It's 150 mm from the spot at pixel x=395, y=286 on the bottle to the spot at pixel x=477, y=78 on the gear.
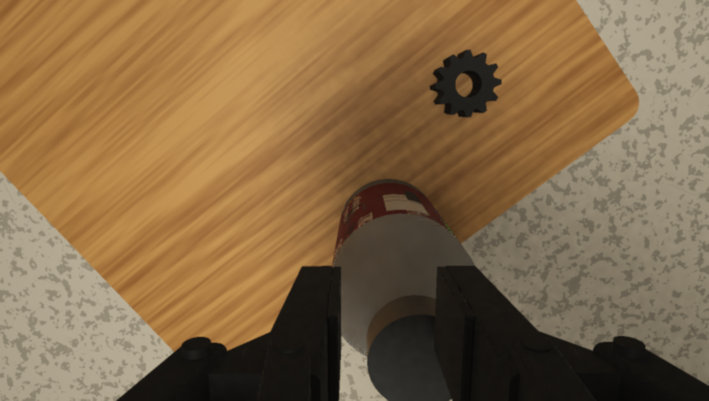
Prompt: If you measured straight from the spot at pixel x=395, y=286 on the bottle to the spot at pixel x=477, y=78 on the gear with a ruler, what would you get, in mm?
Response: 150 mm

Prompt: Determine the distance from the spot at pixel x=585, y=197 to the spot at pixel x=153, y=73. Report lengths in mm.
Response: 275 mm

